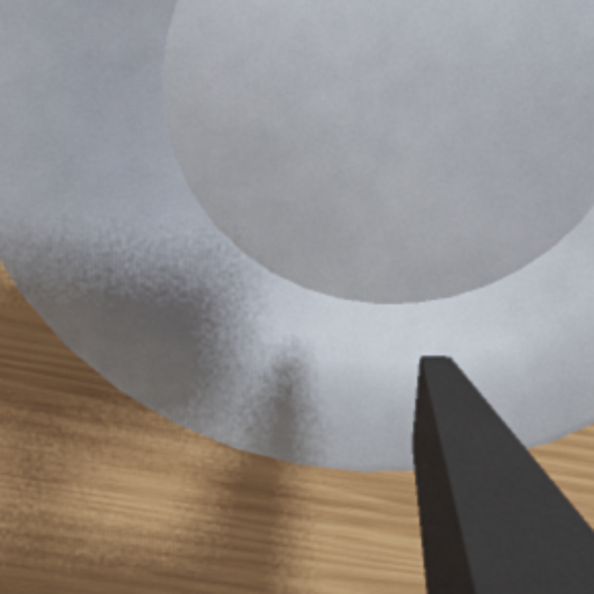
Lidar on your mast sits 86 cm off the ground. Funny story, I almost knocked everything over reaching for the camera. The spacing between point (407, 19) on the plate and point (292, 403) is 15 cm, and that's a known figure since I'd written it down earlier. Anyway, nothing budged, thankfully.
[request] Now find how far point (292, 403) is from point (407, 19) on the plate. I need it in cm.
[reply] 15 cm
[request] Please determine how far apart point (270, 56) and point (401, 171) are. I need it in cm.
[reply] Approximately 6 cm
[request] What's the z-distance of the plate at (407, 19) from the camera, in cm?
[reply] Approximately 25 cm
